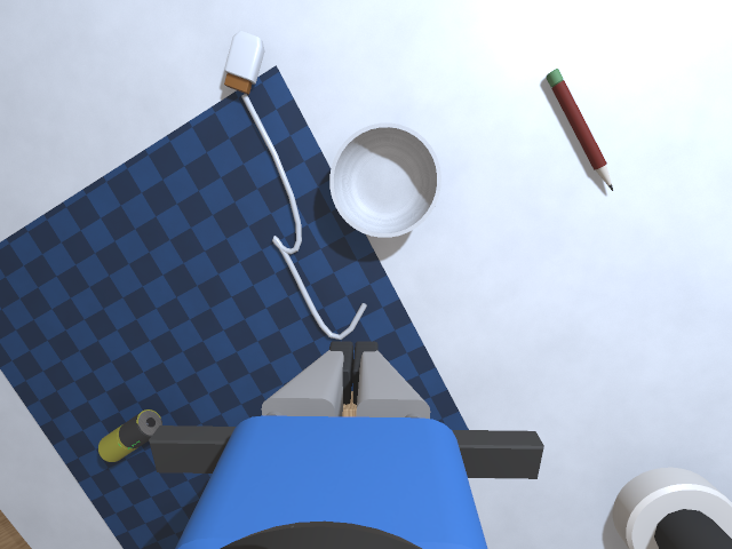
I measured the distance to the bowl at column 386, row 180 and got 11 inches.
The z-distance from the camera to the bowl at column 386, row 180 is 11 inches.
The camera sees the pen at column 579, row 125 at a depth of 10.2 inches.
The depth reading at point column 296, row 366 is 12.4 inches.
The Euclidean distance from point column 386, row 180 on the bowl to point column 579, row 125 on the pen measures 5.6 inches.
